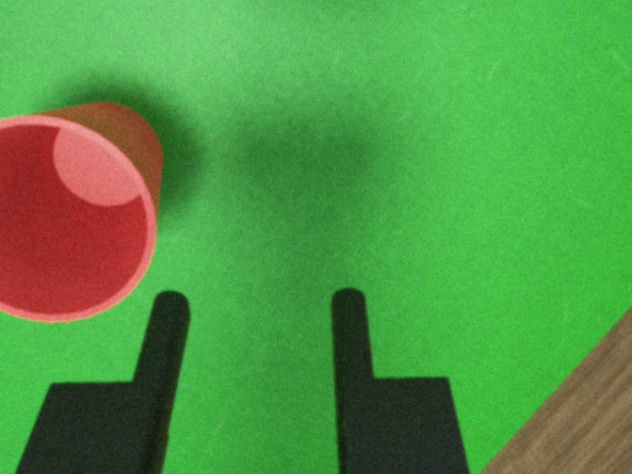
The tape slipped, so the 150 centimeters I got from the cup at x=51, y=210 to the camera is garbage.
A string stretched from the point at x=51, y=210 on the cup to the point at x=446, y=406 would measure 26.4 centimeters.
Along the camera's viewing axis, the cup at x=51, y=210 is 31.5 centimeters out.
